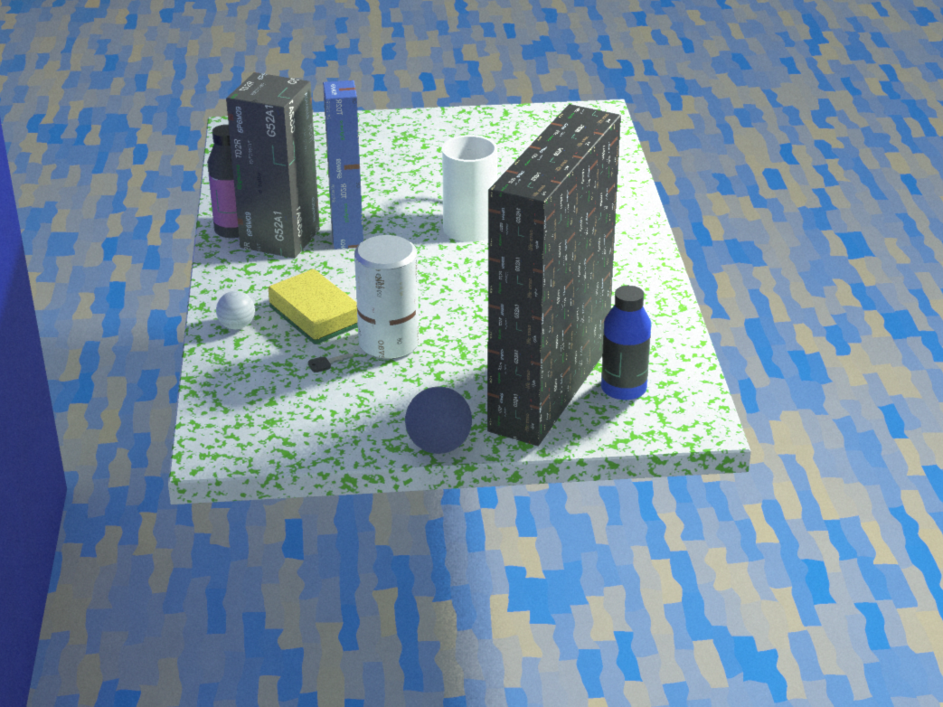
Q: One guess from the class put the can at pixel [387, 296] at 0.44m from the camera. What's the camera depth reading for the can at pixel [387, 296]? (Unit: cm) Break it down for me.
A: Actual size ≈ 6.4 cm
Edges: (356, 297), (417, 296)
Apparent size = sqrt((417 - 356)^2 + (297 - 296)^2) = 61 px
Focal length ≈ 1640 px
Depth = focal length * actual size / apparent size = 1640 * 6.4 / 61 = 172.1 cm
